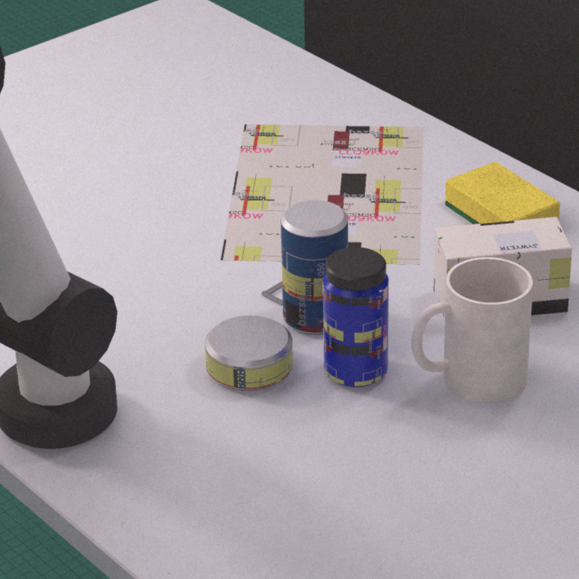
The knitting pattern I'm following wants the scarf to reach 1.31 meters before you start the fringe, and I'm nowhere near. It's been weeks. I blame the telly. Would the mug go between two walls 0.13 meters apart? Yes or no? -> yes
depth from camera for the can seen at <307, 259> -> ~1.99 meters
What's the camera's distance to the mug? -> ~1.89 meters
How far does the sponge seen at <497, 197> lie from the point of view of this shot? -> ~2.19 meters
